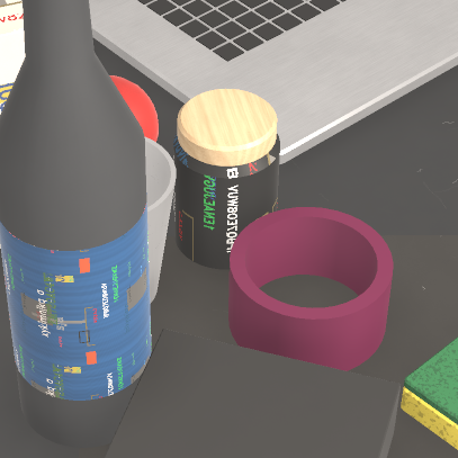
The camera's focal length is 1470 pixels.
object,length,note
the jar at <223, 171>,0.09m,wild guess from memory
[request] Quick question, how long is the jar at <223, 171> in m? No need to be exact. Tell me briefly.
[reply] The span of the jar at <223, 171> along its longest direction is 0.11m.
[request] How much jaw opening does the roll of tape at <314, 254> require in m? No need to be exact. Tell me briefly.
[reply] Width-wise, the roll of tape at <314, 254> comes in at 0.09m.
